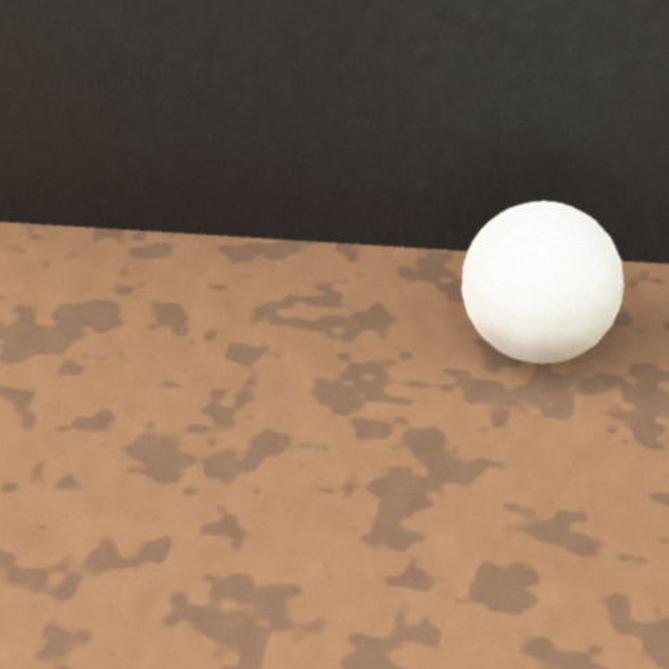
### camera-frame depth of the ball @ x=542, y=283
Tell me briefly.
Roughly 28.5 cm from the viewpoint.

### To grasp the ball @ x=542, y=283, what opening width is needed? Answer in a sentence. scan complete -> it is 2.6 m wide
Roughly 2.6 cm. The 2.6 m figure must have the wrong number or unit.

